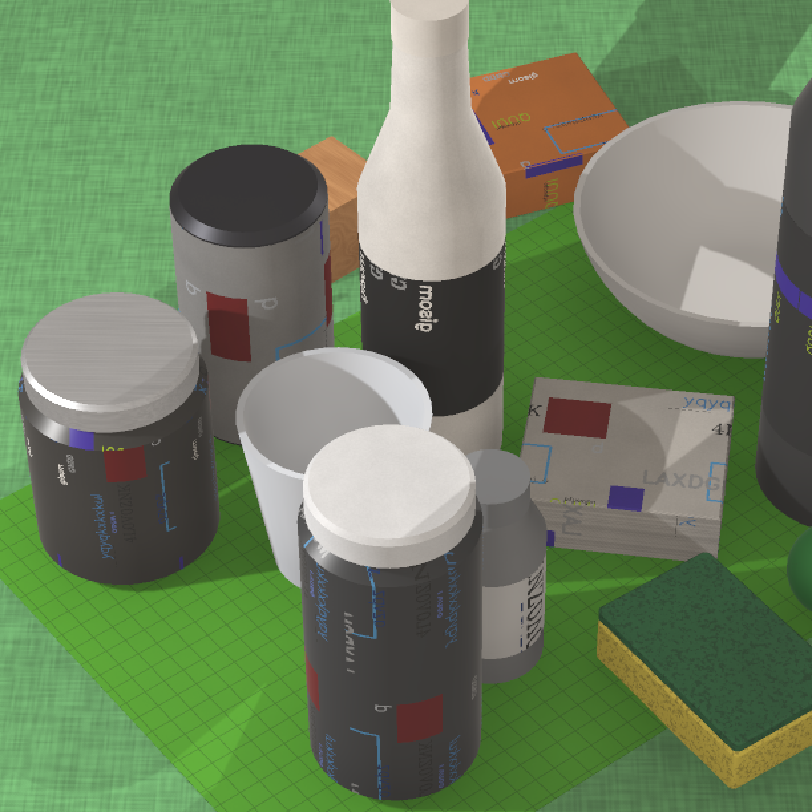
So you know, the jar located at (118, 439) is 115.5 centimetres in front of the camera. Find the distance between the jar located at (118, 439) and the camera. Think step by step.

Depth = 115.5 cm (as stated)
Answer: 115.5 cm
